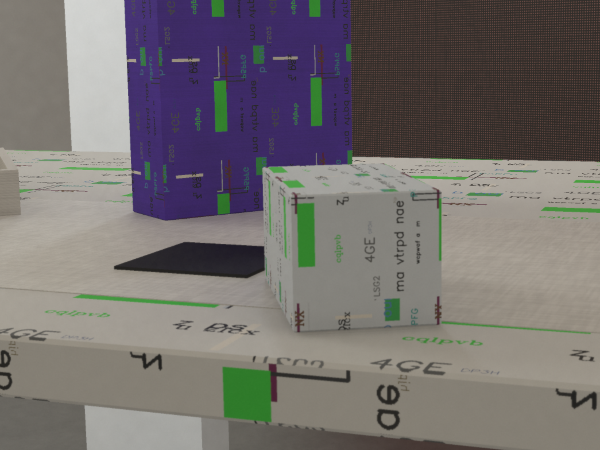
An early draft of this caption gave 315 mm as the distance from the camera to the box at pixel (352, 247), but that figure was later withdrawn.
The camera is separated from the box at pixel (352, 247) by 510 mm.
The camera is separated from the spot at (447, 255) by 691 mm.
